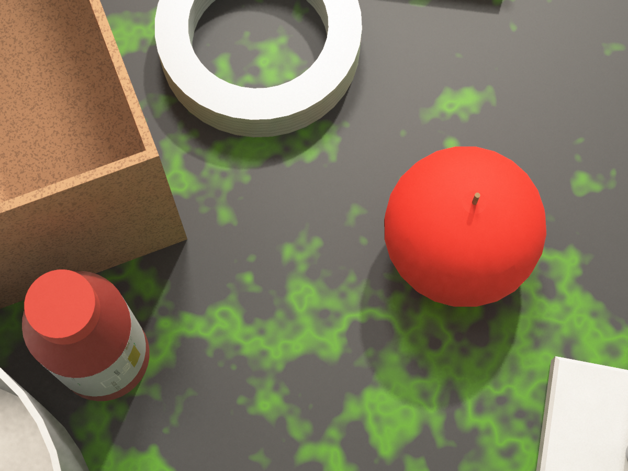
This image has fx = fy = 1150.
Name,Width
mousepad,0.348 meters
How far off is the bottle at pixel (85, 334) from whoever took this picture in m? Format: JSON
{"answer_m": 0.494}

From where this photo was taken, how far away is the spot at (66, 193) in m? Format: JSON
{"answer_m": 0.495}

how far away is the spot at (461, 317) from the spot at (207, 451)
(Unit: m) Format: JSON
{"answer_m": 0.147}

